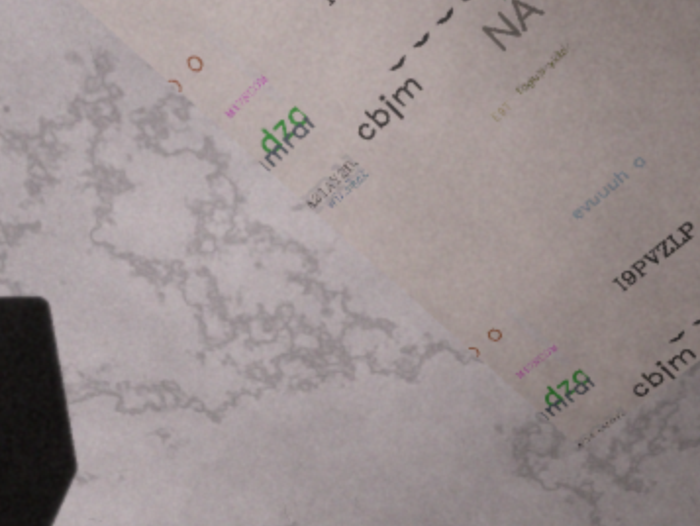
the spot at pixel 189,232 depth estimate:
32 centimetres.
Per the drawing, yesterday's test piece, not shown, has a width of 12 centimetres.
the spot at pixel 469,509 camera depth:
36 centimetres.
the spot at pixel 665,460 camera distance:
35 centimetres.
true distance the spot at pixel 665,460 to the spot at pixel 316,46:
19 centimetres.
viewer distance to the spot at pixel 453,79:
29 centimetres.
